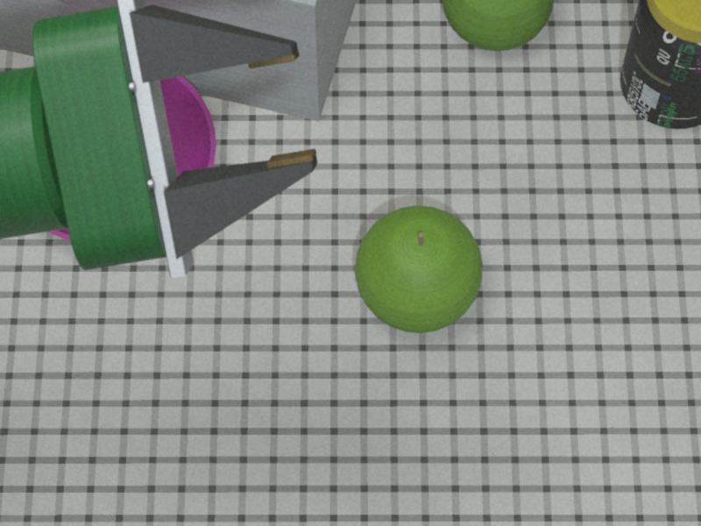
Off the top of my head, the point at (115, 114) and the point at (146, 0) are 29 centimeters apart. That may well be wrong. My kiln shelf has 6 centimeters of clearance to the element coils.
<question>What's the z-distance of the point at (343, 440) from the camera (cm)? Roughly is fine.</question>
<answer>About 95 centimeters.</answer>
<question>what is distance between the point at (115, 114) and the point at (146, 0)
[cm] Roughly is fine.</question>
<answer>Around 36 centimeters, point to point.</answer>
